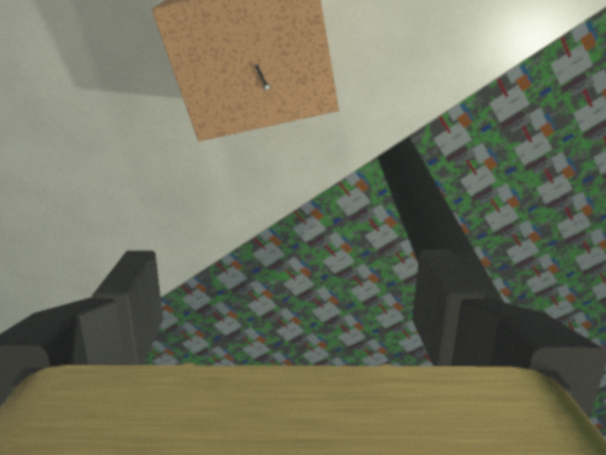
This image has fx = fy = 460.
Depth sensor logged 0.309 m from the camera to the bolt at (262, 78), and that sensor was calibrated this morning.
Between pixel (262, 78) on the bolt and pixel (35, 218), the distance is 0.324 m.
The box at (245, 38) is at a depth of 0.298 m.
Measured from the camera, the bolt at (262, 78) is 0.309 m away.
